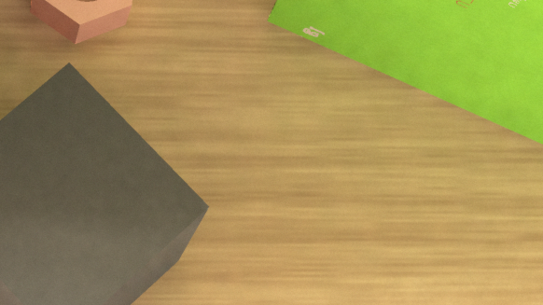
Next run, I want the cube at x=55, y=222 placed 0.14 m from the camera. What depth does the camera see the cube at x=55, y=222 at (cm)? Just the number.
29.9
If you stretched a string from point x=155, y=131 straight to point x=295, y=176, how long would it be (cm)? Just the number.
2.9
